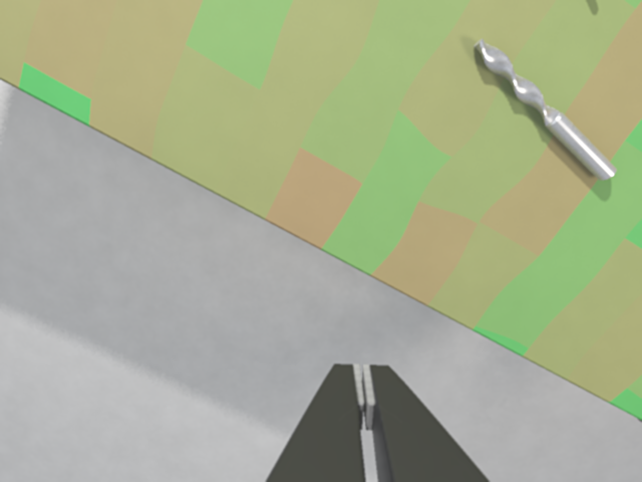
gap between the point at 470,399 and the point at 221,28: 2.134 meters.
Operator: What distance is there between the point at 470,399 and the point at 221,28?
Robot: 2.134 meters
